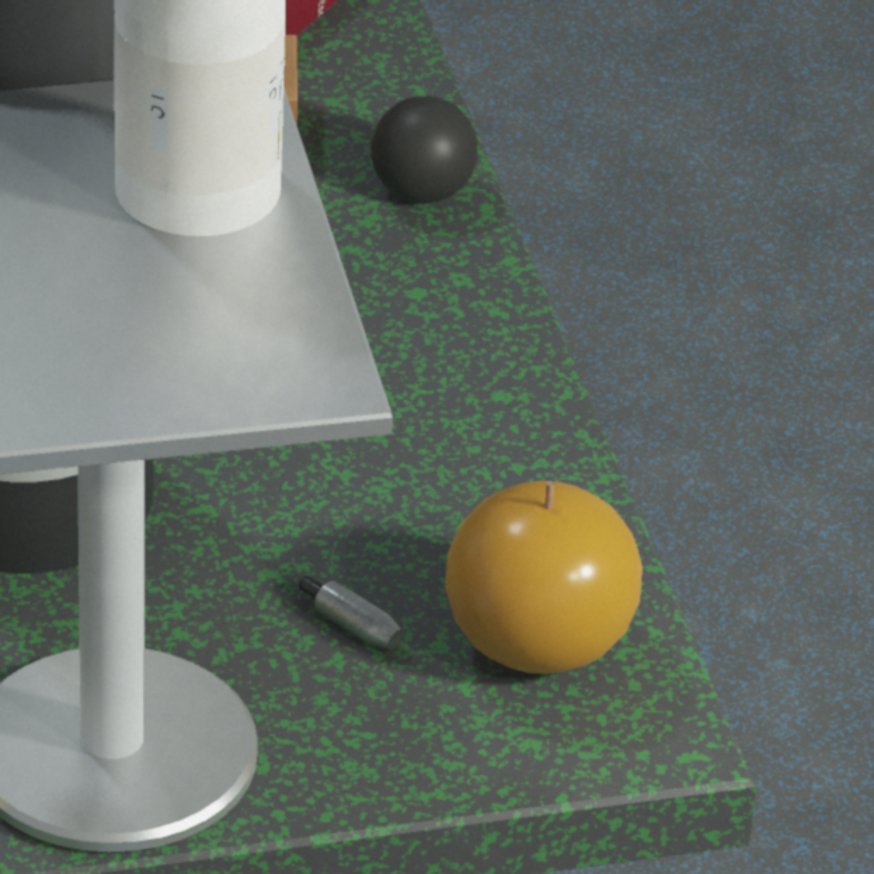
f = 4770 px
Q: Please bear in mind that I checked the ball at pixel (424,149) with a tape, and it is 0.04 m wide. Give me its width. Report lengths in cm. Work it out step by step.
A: True size = 4.0 cm, as given
No estimate is needed, so the answer is 4.0 cm.
